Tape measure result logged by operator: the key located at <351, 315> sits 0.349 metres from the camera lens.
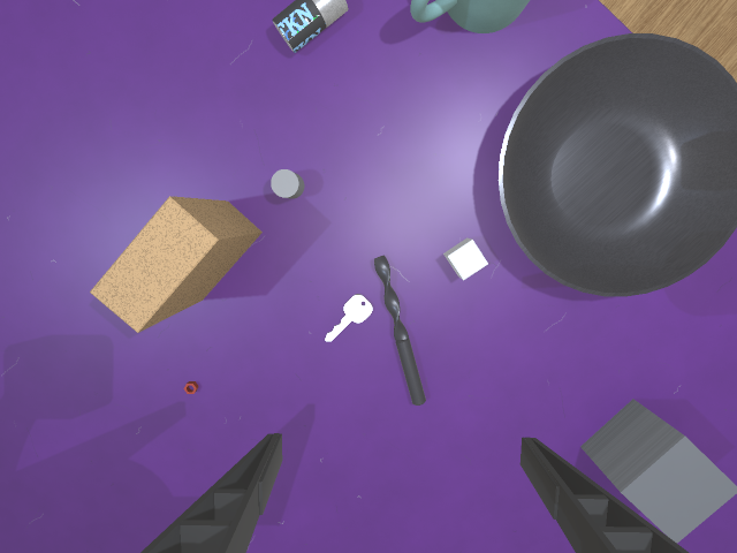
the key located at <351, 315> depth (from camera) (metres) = 0.349
